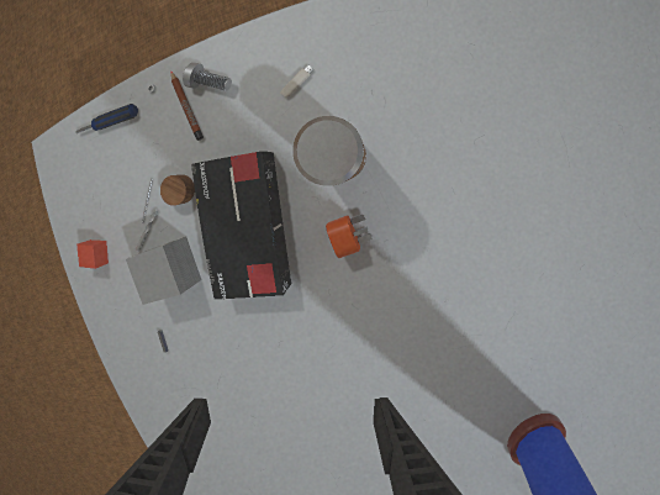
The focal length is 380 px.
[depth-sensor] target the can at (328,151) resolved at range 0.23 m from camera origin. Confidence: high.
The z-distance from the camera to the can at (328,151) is 0.23 m.
